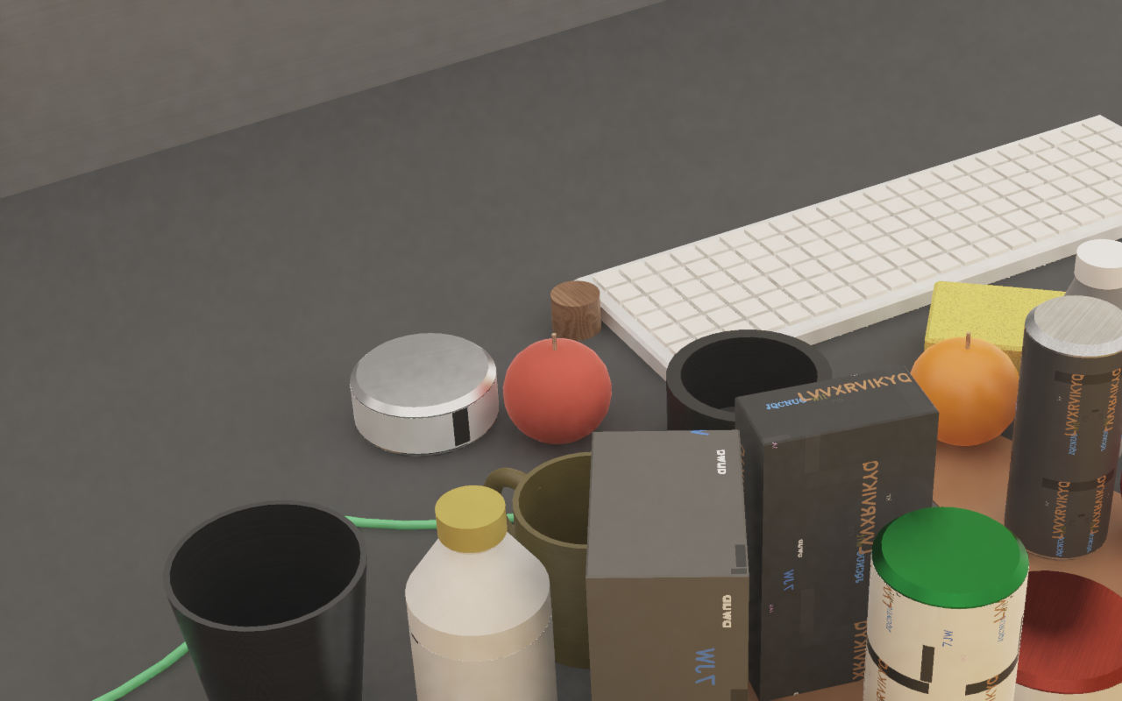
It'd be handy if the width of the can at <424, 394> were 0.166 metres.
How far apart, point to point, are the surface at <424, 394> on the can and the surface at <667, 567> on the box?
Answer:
0.345 metres
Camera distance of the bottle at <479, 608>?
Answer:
0.804 metres
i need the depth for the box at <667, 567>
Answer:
0.758 metres
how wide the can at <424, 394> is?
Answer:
0.083 metres
